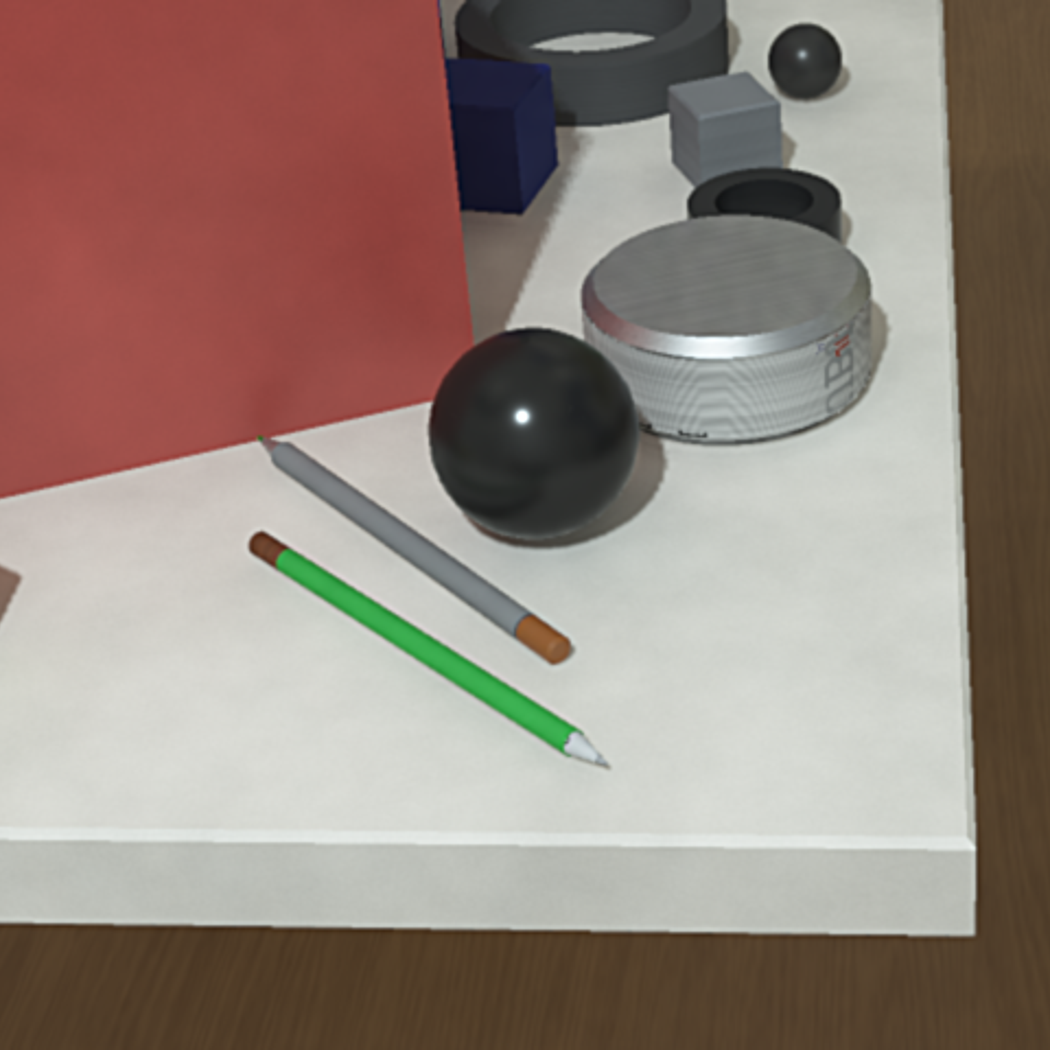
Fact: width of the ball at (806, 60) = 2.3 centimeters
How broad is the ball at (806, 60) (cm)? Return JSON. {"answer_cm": 2.3}
